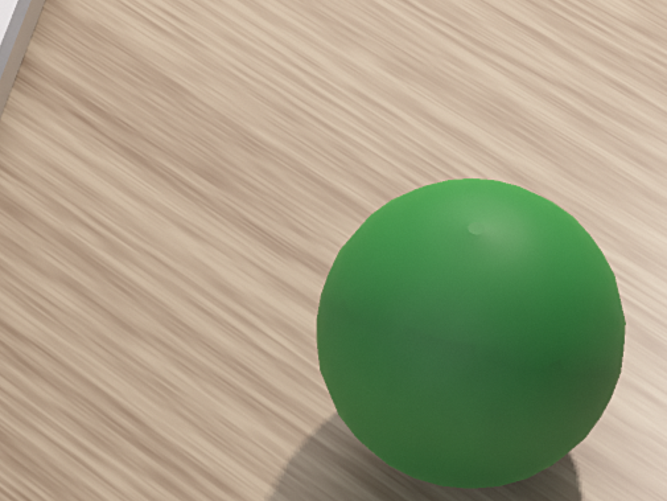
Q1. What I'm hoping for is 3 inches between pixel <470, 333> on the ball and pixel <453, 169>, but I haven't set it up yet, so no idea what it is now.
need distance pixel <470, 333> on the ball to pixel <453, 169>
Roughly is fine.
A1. 4 inches

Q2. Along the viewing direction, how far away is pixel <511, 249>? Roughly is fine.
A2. 18 inches

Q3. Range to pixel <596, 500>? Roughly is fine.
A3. 19 inches

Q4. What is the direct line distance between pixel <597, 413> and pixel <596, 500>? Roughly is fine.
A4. 1 inch

